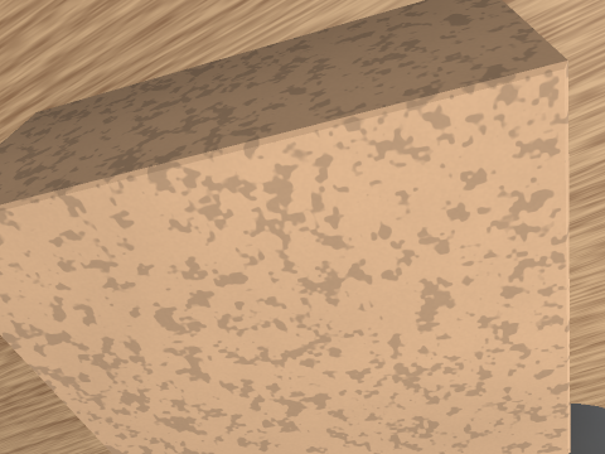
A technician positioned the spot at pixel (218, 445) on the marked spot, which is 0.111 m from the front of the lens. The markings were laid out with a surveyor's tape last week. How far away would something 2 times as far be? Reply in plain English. Going by the figure you gave, it's 0.222 m.
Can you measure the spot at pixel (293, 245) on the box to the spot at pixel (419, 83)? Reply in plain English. I get 0.029 m.
